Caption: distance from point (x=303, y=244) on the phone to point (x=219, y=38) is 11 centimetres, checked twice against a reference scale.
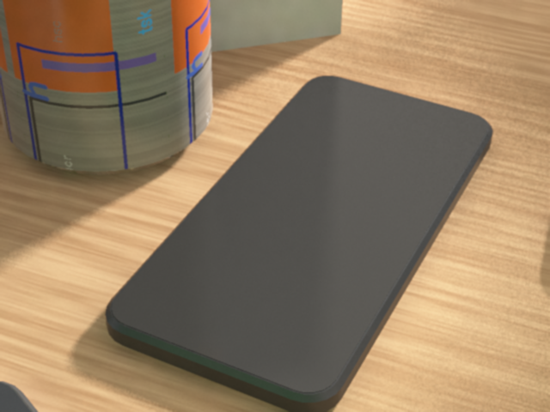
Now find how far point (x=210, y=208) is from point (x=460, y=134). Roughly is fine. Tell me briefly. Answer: Between point (x=460, y=134) and point (x=210, y=208), the distance is 8 centimetres.
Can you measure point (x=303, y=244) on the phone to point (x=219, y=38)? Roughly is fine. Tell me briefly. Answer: Taking depth into account, point (x=303, y=244) on the phone and point (x=219, y=38) are 11 centimetres apart.
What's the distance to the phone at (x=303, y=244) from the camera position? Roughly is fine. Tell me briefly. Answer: In camera coordinates, the phone at (x=303, y=244) has a depth of 27 centimetres.
